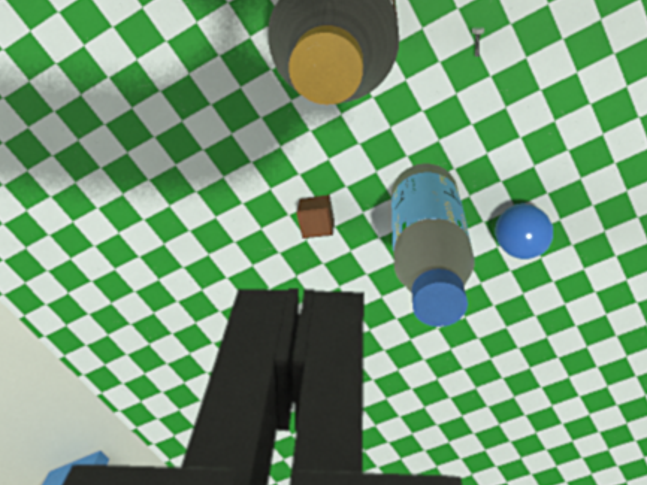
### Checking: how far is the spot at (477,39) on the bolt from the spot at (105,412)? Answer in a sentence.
Between the spot at (477,39) on the bolt and the spot at (105,412), the distance is 168.9 cm.

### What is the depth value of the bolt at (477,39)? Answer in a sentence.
The bolt at (477,39) has a depth from the camera of 38.7 cm.

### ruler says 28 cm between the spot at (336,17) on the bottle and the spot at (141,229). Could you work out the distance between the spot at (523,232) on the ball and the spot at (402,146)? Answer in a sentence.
The distance from the spot at (523,232) on the ball to the spot at (402,146) is 10 cm.

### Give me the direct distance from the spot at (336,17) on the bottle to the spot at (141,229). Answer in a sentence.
As the crow flies, the spot at (336,17) on the bottle to the spot at (141,229) is 28 cm.

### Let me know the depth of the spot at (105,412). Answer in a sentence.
Measured from the camera, the spot at (105,412) is 177.1 cm away.

